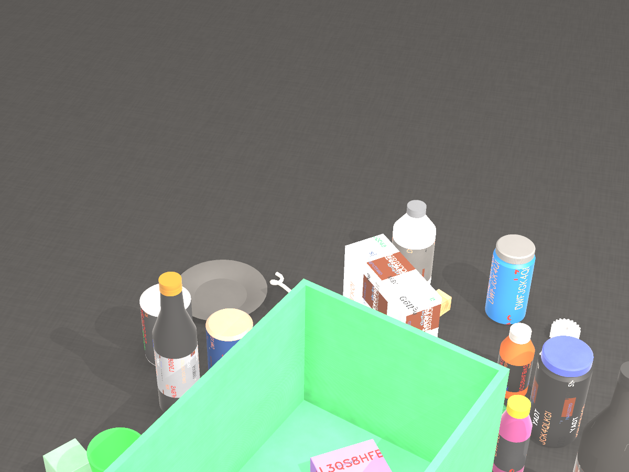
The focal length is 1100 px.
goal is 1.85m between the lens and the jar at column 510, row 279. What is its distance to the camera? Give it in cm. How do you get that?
Physical size: about 14.4 cm
Endpoints: (504, 323), (517, 234)
Size in the image = sqrt((517 - 504)^2 + (323 - 234)^2) = 90 px
Distance = focal length * physical size / size in the image = 1100 * 14.4 / 90 = 176.0 cm
